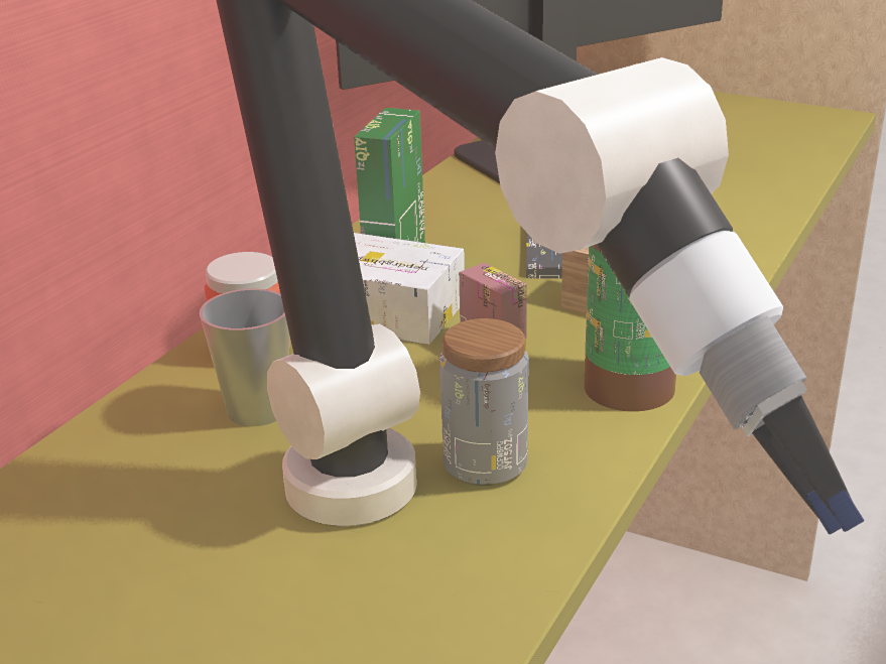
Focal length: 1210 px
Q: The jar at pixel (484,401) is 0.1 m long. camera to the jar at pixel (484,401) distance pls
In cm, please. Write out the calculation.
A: Actual size = 10.0 cm (given)
Endpoints: (483, 318), (483, 485)
Size in the image = 485 - 318 = 167 px
Depth = focal length * actual size / size in the image = 1210 * 10.0 / 167 = 72.5 cm
